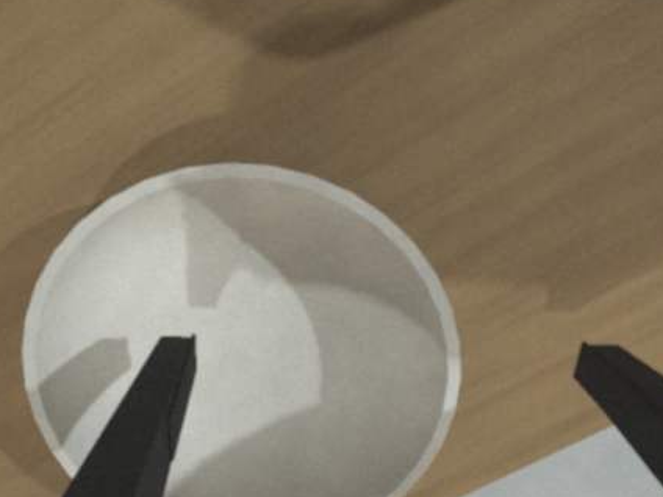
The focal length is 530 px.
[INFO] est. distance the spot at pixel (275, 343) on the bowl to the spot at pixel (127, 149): 2.7 in
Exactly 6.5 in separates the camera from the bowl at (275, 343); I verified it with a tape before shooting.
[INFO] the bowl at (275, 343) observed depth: 6.5 in
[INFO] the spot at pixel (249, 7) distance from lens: 5.6 in
